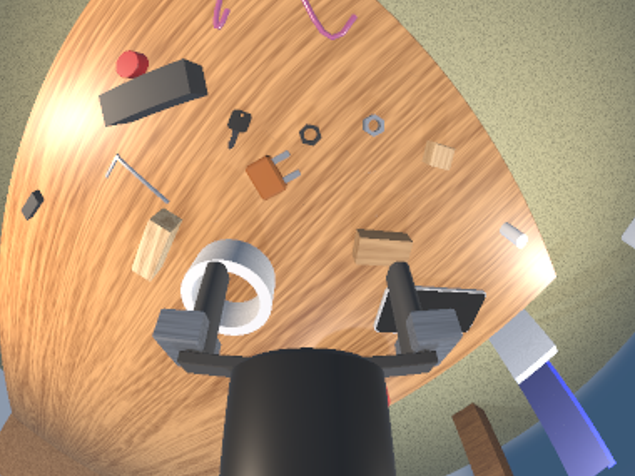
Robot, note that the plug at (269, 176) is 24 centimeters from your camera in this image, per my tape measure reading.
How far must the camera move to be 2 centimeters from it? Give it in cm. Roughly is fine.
22 centimeters
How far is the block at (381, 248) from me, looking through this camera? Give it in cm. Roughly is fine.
26 centimeters
